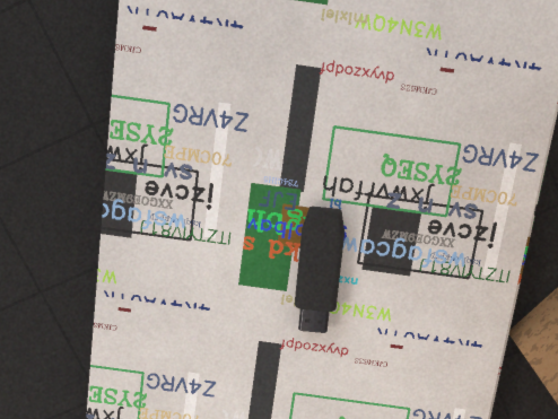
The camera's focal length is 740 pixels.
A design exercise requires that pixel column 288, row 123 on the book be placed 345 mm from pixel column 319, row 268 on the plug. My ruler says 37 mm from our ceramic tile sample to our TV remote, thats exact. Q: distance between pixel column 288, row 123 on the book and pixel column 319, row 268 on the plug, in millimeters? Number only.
40
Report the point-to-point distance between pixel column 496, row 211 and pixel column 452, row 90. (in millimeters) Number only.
36
